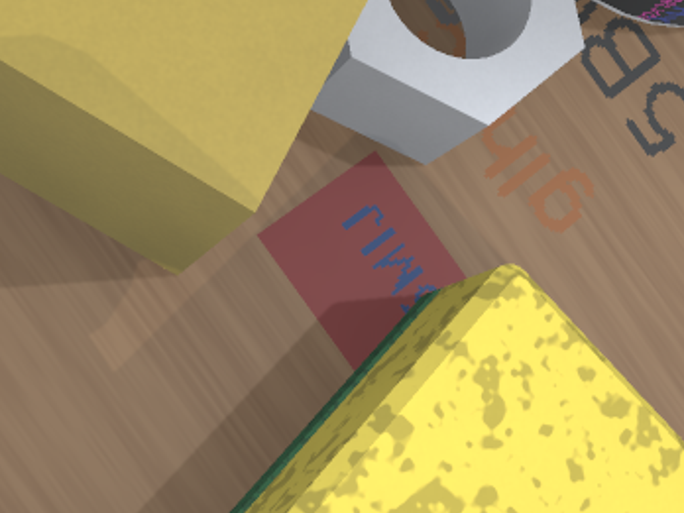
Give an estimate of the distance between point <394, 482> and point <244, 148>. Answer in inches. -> About 2 inches, straight-line.
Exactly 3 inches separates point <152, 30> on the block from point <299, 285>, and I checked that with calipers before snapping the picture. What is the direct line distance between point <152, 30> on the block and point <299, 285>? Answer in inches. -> Using the given value, 3 inches.
